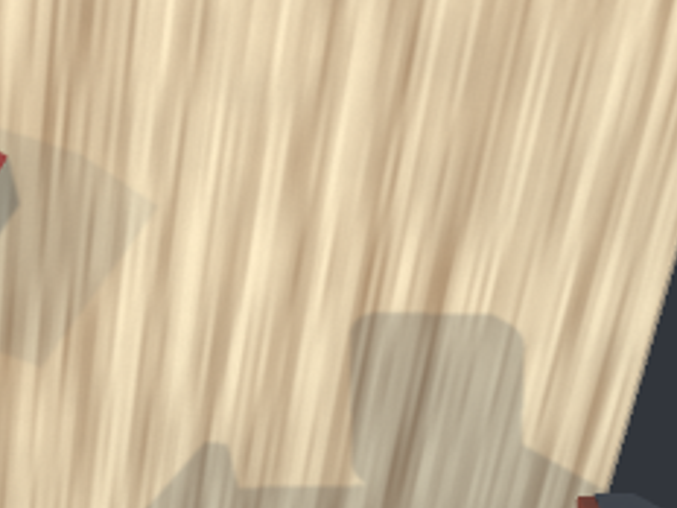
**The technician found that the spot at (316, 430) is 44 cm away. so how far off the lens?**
44 cm

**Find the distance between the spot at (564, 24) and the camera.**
around 39.4 cm

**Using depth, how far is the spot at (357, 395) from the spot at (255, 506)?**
around 6 cm

